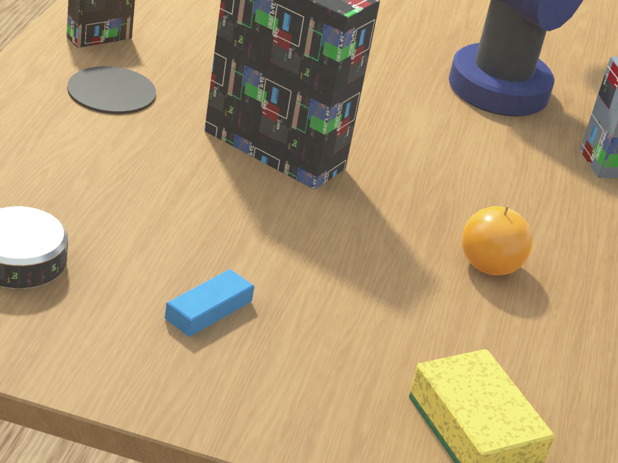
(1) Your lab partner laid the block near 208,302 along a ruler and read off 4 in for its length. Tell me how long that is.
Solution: 4 in.
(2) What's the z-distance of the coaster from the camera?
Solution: 69.4 in.
